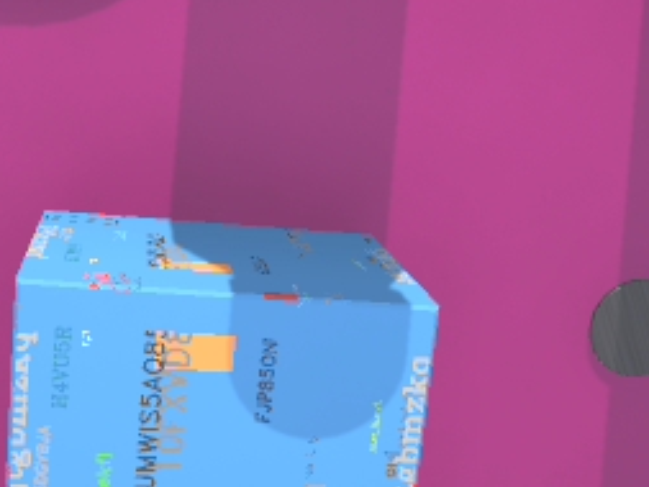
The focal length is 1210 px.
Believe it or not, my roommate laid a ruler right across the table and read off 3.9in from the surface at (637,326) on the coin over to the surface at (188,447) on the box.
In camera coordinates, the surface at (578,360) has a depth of 8.9in.
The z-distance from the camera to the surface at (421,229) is 8.5in.
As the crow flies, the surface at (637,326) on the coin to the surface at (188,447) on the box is 3.9in.
